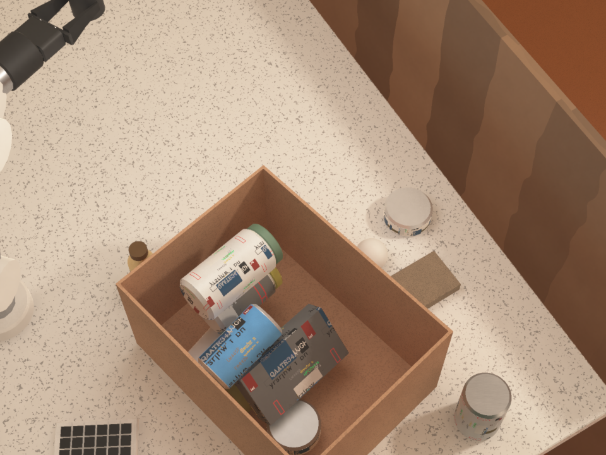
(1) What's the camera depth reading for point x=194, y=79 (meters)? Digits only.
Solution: 1.99
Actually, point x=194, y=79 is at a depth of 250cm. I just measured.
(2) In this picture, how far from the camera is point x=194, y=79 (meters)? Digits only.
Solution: 2.5
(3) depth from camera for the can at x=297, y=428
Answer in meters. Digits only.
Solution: 2.01
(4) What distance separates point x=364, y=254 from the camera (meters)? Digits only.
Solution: 1.95
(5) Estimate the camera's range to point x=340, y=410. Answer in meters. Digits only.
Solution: 2.08
